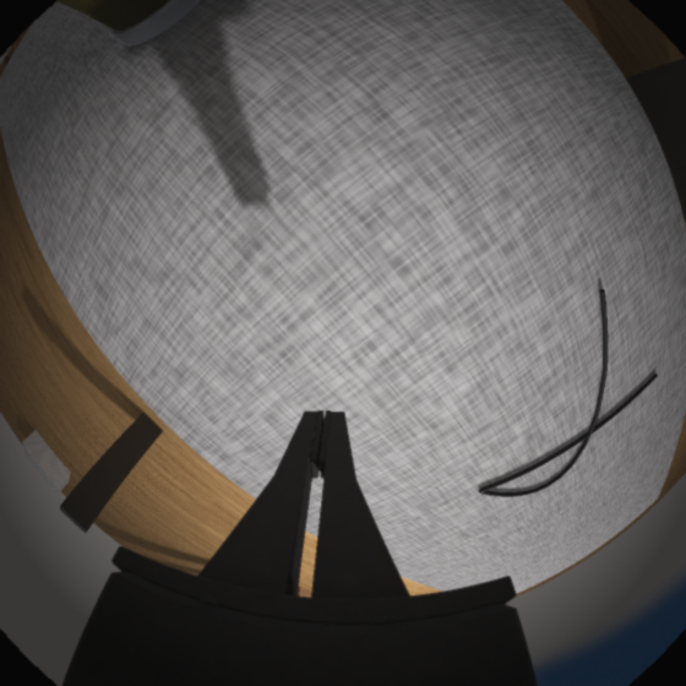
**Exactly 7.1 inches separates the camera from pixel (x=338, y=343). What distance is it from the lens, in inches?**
7.1 inches

